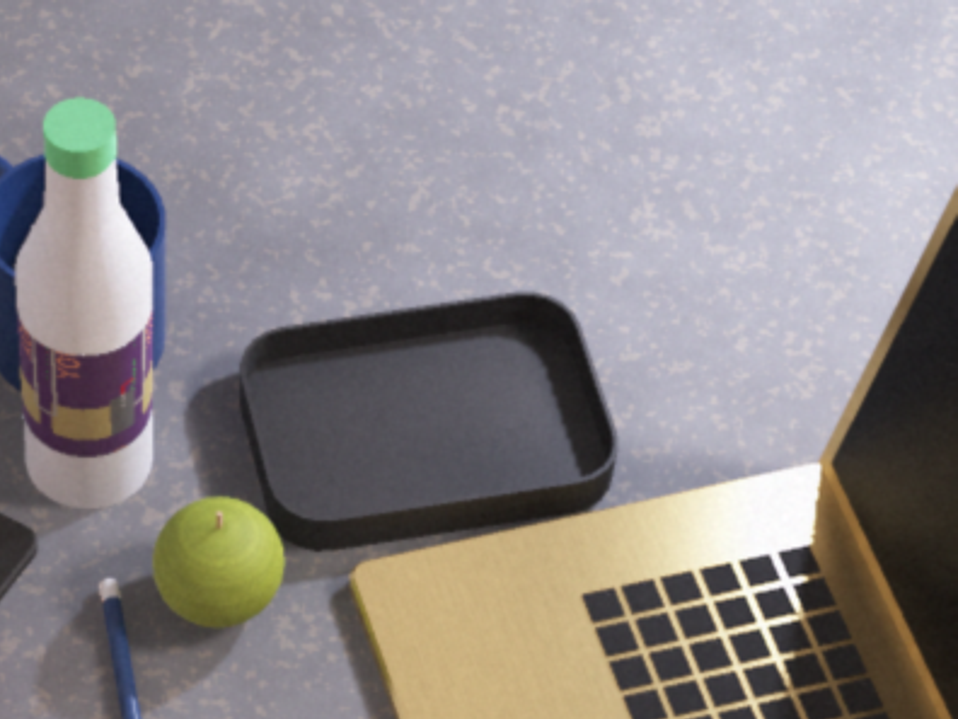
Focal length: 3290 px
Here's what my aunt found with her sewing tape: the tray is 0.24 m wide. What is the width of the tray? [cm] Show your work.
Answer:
Real span ≈ 24.0 cm (as stated)
There's nothing to calculate: the width is 24.0 cm.
